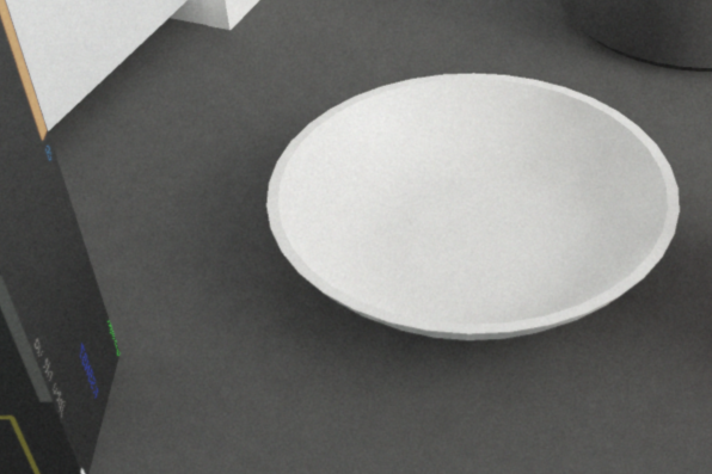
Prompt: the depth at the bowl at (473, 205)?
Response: 31.5 centimeters

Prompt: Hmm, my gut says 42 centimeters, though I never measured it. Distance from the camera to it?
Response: 31.5 centimeters

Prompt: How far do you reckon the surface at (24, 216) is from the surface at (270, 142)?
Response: 14 centimeters

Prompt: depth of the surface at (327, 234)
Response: 30.1 centimeters

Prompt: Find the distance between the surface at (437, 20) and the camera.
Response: 40.6 centimeters

